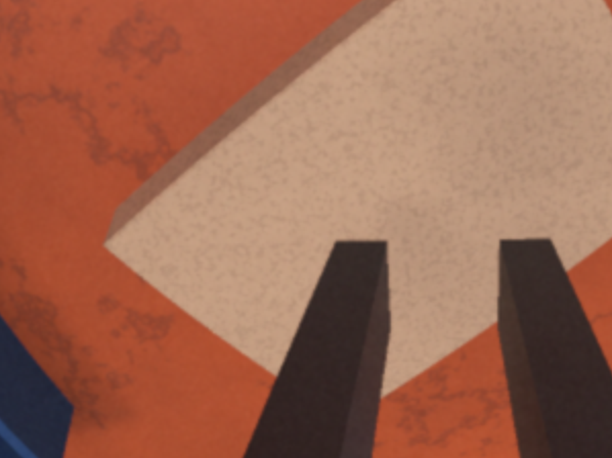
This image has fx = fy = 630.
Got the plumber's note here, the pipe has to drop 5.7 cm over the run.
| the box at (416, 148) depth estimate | 16.5 cm. |
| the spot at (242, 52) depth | 17 cm. |
